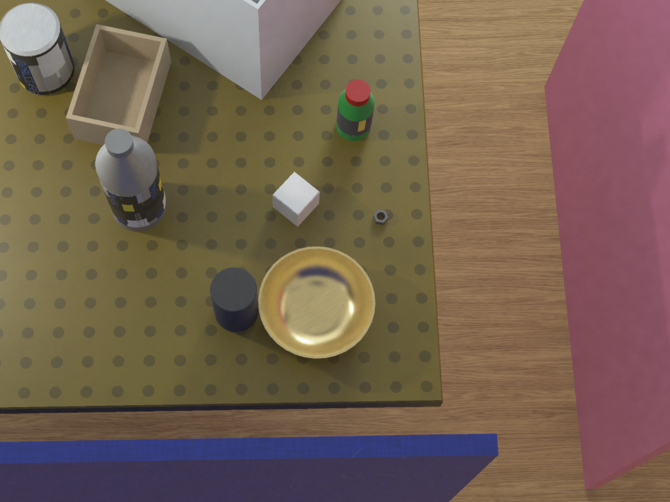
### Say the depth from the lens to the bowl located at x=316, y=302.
1.39m

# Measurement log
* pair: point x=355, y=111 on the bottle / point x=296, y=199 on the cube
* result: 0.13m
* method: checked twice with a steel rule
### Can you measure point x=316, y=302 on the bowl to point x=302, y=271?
0.04m

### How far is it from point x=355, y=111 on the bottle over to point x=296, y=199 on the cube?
0.13m

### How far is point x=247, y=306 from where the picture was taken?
1.31m

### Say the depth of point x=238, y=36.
1.37m

